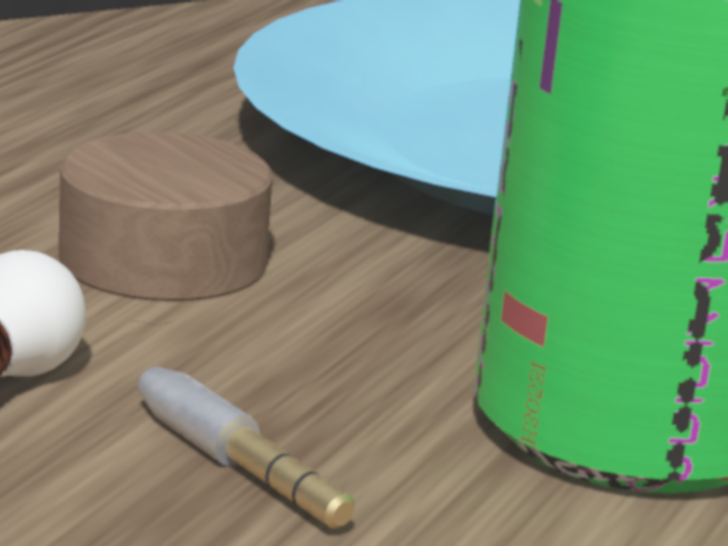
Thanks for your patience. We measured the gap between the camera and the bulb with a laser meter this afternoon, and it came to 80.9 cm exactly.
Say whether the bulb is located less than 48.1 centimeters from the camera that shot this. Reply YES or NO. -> NO
